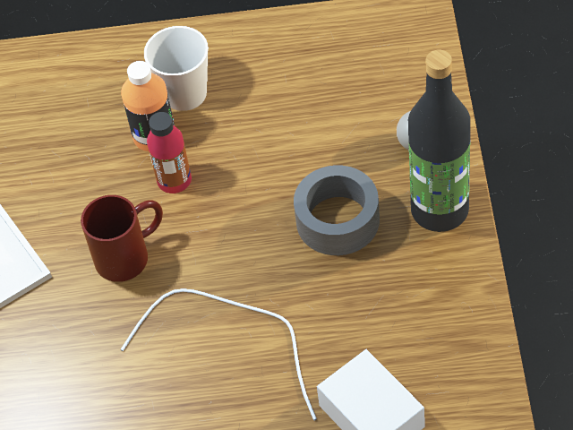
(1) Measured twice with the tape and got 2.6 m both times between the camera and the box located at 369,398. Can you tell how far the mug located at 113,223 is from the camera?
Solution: The camera is 2.9 m from the mug located at 113,223.
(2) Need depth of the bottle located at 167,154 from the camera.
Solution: 2.8 m from the camera.
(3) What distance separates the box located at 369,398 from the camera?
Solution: That's given as 2.6 m.
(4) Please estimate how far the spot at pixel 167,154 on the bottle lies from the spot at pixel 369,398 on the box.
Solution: Straight line: 0.6 m.
